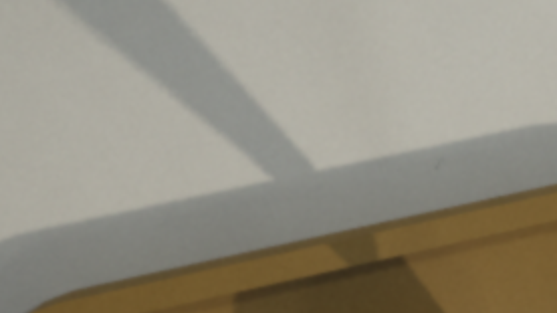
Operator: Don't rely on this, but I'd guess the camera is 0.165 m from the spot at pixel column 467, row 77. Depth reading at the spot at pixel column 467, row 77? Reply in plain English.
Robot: I'd estimate 0.14 m.
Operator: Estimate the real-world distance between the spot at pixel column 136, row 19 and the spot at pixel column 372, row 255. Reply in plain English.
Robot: About 0.093 m.
